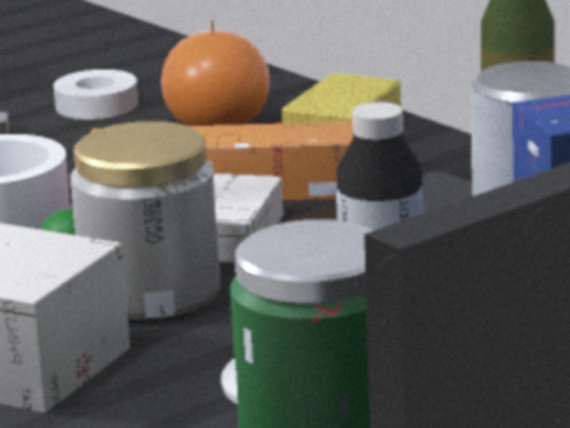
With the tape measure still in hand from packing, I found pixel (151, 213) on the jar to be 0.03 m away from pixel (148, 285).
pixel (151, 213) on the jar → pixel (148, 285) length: 0.03 m.
